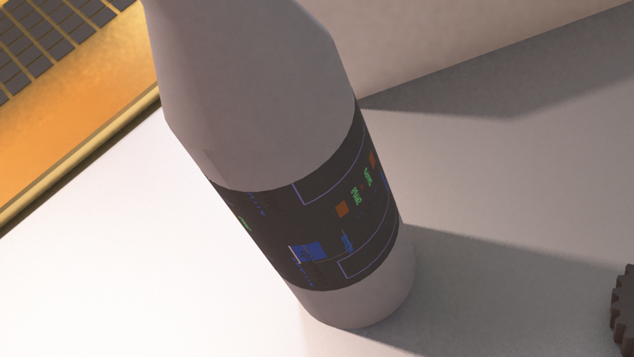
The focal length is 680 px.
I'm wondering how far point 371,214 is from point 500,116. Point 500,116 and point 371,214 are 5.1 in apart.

5.1 in

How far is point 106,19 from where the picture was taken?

Approx. 19 in

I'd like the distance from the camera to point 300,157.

Approx. 8.2 in

